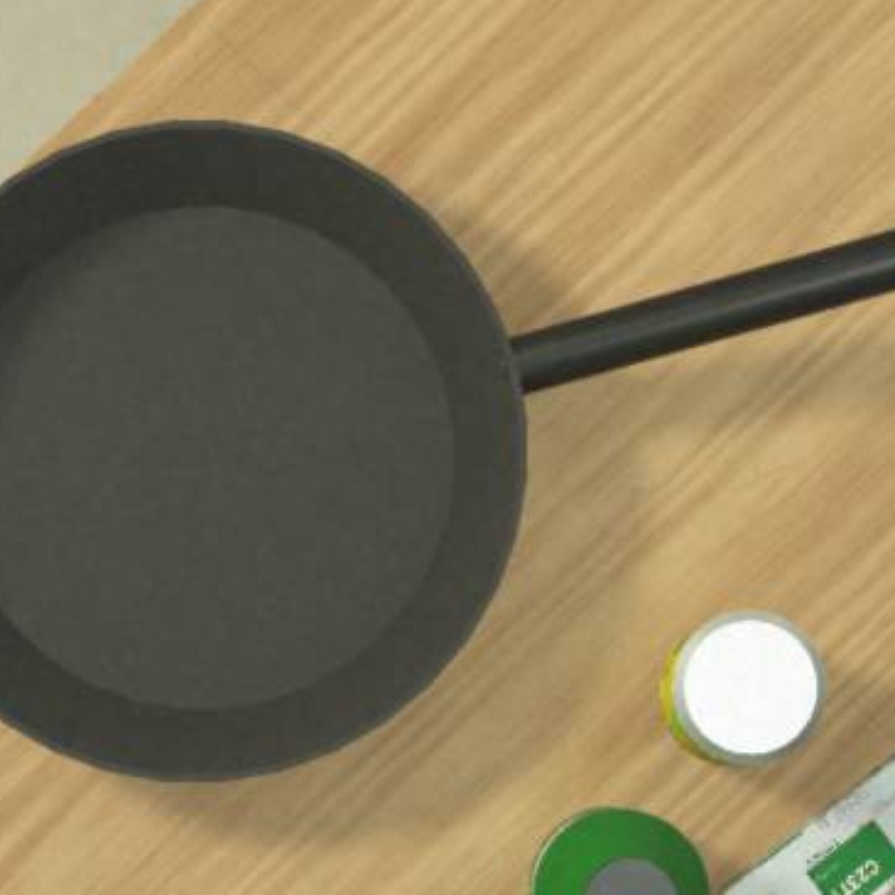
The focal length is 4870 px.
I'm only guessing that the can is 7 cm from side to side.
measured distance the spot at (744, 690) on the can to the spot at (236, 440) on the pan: 24 cm
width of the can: 6 cm
